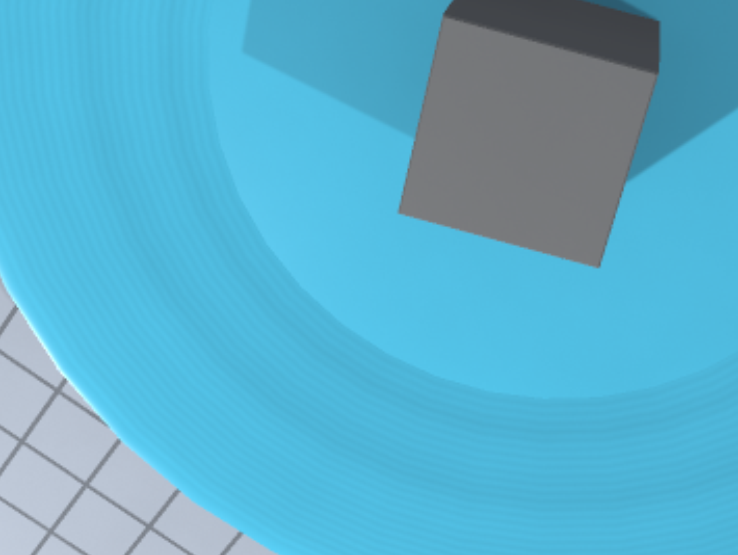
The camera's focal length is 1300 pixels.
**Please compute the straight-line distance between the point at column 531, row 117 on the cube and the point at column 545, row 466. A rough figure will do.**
Roughly 11cm

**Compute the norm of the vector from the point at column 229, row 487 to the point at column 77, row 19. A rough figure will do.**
Roughly 12cm

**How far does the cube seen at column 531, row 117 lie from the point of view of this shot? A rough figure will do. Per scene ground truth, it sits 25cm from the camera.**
25cm

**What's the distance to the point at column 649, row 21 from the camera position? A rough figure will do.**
Roughly 28cm

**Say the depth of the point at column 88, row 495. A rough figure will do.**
Roughly 37cm

